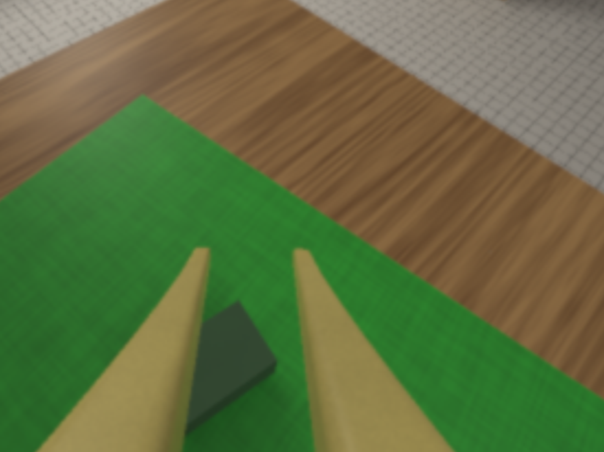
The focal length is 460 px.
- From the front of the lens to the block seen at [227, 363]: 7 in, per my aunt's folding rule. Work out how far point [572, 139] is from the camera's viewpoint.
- 50.8 in
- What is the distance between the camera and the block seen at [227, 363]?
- 7 in
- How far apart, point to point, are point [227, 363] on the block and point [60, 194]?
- 4.8 in
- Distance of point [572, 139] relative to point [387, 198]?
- 49.5 in
